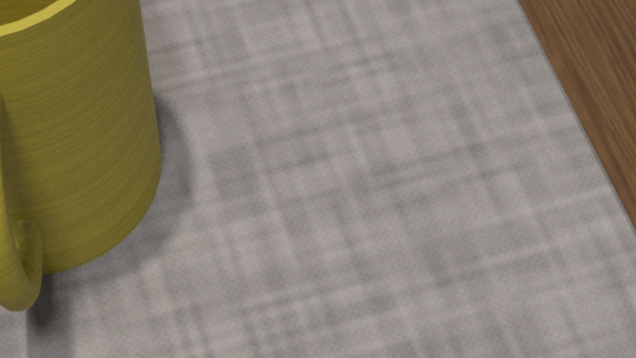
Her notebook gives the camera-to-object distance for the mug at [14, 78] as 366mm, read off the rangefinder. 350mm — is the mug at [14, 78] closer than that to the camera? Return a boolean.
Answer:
false
